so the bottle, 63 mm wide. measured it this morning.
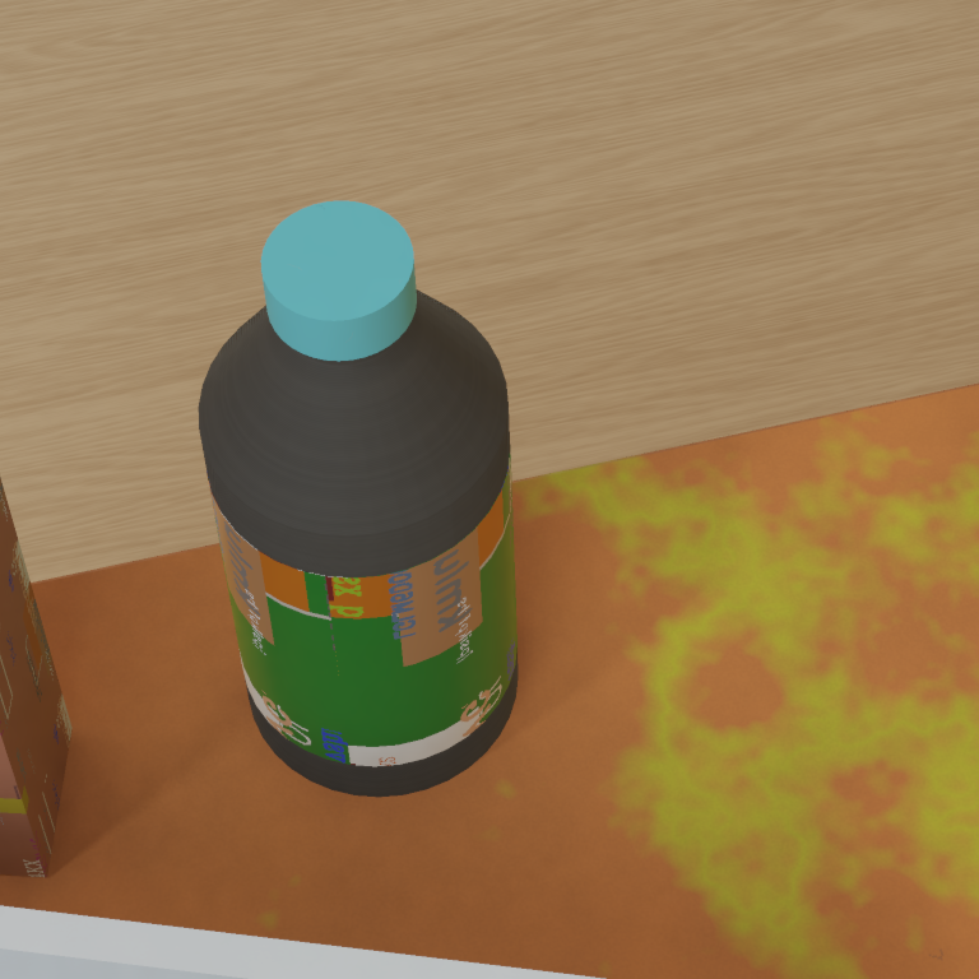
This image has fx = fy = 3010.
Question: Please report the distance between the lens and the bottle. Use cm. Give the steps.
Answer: Physical span ≈ 6.3 cm (your figure)
Endpoints: (213, 506), (511, 490)
Apparent span = √((511 − 213)² + (506 − 490)²) = 298 px
Depth = focal length × physical span ÷ apparent span = 3010 × 6.3 ÷ 298 = 63.6 cm
